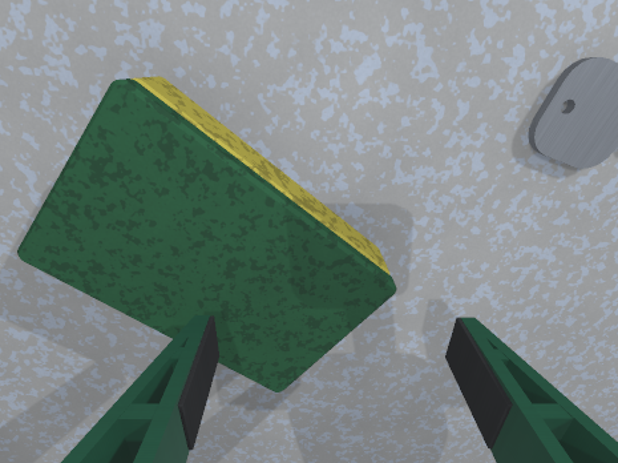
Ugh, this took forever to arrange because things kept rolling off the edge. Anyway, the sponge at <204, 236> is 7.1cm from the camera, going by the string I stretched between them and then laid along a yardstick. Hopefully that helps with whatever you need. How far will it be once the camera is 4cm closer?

Going by the figure you gave, it's 3.1cm.

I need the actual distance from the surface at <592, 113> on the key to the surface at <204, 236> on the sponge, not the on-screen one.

Straight line: 9.7cm.

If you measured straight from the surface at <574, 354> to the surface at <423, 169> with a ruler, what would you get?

It comes to 9.8cm.

